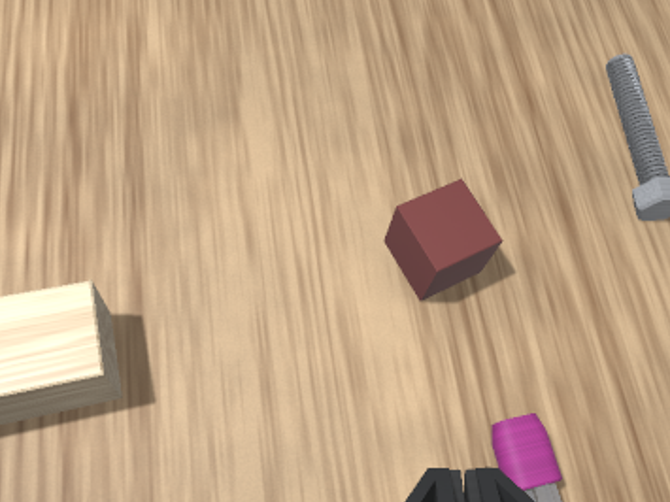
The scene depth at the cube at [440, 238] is 0.217 metres.
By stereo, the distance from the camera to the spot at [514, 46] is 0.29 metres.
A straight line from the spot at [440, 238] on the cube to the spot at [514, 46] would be 0.122 metres long.
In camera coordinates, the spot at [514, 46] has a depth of 0.29 metres.
